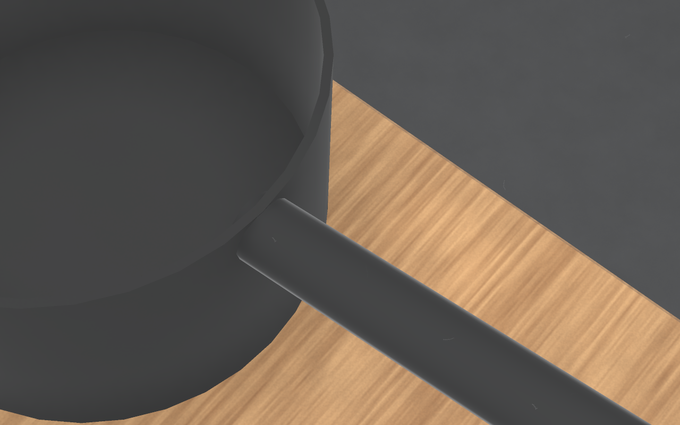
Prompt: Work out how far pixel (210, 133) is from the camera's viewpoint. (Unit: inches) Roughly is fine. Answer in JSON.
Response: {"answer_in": 19}

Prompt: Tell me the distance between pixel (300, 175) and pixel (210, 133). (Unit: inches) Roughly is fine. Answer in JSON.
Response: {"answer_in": 5}

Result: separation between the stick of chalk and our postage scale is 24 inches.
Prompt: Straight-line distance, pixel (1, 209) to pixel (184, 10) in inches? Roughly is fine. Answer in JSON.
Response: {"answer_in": 4}

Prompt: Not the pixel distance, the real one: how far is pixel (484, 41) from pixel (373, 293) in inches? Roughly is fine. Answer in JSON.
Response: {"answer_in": 42}

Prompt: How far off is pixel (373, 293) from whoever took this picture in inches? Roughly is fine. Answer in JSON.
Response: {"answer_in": 14}

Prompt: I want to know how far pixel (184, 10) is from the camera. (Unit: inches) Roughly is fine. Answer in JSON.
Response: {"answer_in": 20}

